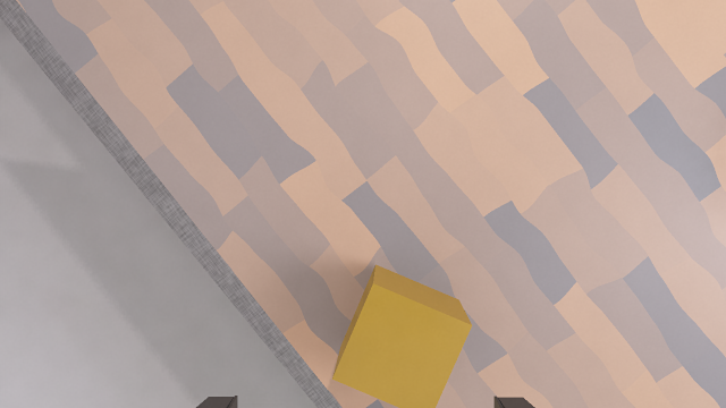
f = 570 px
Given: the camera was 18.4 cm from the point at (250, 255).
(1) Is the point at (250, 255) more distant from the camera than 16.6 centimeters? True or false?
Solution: true
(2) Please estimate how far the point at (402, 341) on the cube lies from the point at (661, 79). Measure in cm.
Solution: approximately 11.2 centimeters
